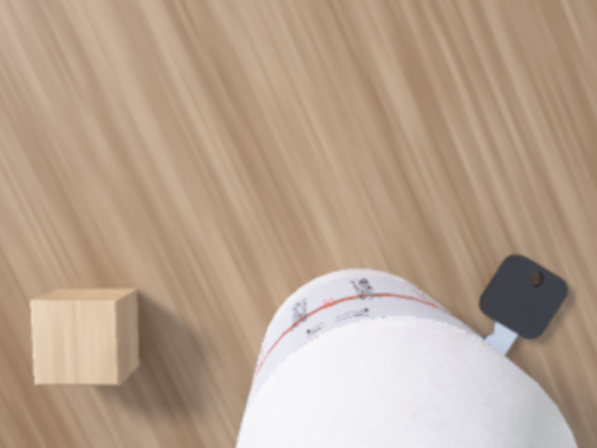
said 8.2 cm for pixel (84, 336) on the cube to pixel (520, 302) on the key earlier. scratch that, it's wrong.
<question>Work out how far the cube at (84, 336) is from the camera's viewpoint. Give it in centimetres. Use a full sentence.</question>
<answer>The cube at (84, 336) has a depth from the camera of 16.2 cm.</answer>
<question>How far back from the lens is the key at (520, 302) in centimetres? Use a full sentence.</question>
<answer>The distance from the camera to the key at (520, 302) is 17.9 cm.</answer>
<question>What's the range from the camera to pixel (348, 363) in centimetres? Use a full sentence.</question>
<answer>The z-distance from the camera to pixel (348, 363) is 9.4 cm.</answer>
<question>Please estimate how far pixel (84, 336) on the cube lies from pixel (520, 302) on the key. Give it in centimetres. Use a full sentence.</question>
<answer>The direct distance between pixel (84, 336) on the cube and pixel (520, 302) on the key works out to 11 cm.</answer>
